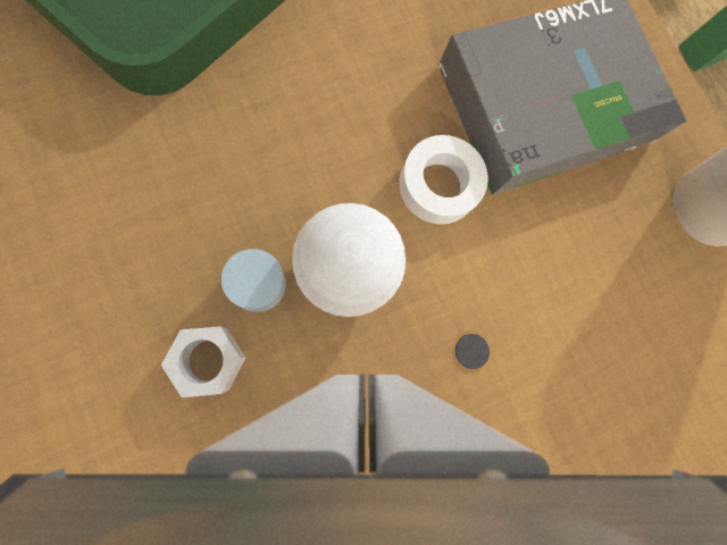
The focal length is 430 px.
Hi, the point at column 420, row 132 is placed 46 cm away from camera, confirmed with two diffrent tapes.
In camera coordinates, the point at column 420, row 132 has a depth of 46 cm.
